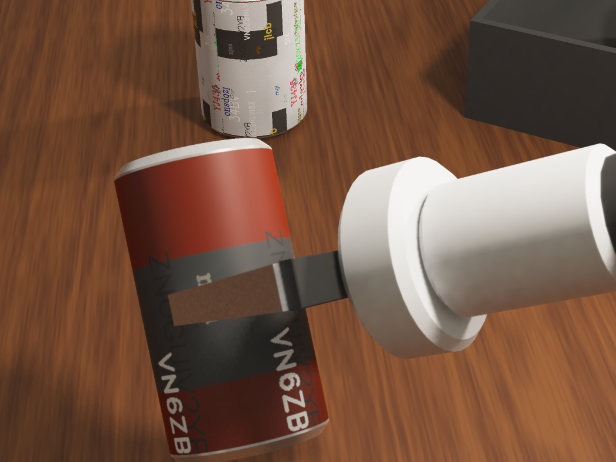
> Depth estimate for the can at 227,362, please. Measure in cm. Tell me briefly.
The can at 227,362 sits about 45.1cm away.
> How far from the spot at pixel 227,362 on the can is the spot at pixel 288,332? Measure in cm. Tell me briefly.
Straight line: 2.8cm.
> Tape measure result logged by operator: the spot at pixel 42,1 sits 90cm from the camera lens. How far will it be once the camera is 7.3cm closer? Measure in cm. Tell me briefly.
That would be 82.7cm.
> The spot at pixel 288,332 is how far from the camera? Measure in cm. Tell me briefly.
42.2cm from the camera.
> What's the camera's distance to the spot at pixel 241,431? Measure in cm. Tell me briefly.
41.1cm from the camera.
